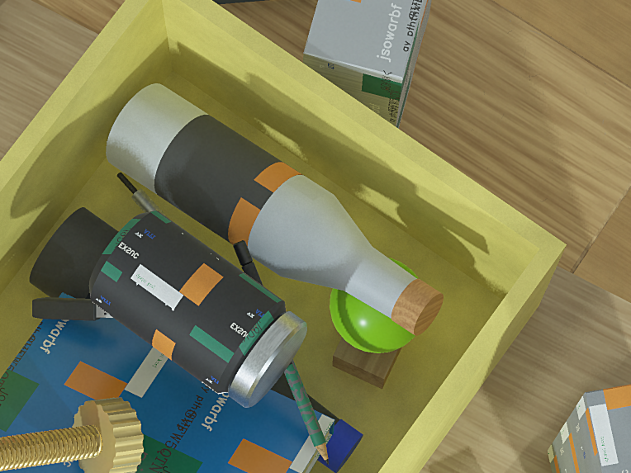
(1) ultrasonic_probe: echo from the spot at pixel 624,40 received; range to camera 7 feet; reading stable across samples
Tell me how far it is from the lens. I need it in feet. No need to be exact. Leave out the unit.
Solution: 7
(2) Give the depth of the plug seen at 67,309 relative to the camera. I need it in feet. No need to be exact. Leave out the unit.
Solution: 4
